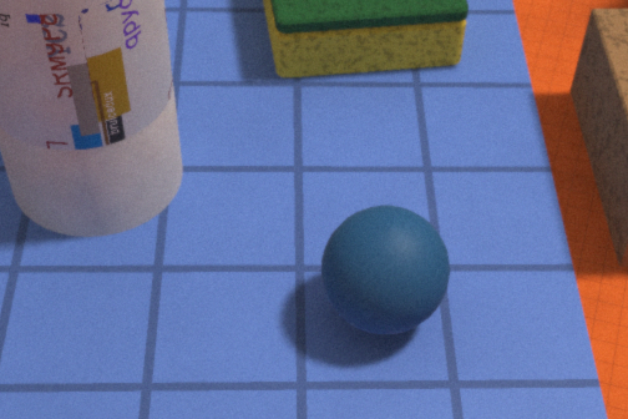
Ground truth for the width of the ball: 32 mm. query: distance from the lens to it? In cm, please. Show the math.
Actual size = 3.2 cm, as given
Opposite edges: (322, 269), (449, 269)
Apparent size = 449 - 322 = 127 px
Focal length ≈ 1050 px
Distance from the camera = focal length * actual size / apparent size = 1050 * 3.2 / 127 = 26.5 cm
